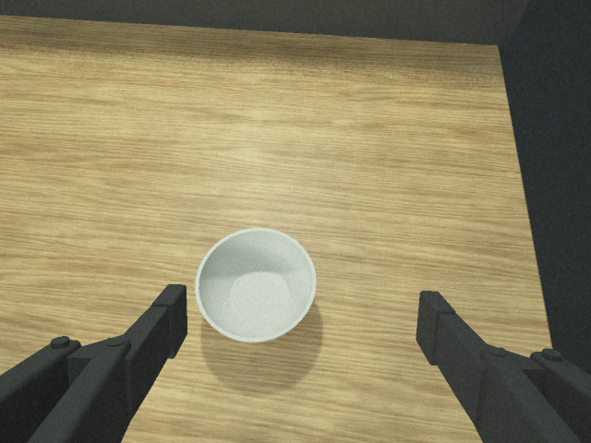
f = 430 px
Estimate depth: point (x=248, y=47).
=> approx. 56.3 centimetres
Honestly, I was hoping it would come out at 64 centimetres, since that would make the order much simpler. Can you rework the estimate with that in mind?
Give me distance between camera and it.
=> approx. 56.3 centimetres
